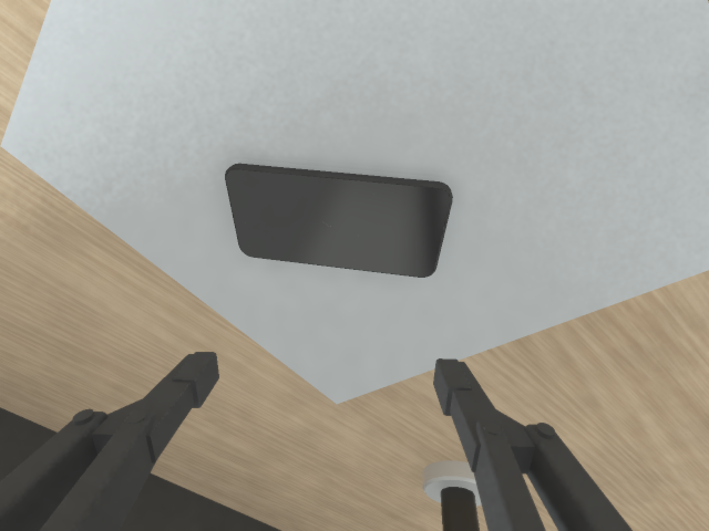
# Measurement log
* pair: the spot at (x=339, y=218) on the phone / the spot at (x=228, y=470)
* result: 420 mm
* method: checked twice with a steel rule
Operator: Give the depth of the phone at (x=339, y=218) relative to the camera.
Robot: 170 mm
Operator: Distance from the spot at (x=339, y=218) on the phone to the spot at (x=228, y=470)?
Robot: 420 mm
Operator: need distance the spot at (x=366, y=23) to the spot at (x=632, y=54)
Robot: 101 mm
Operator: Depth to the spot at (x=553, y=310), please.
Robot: 192 mm
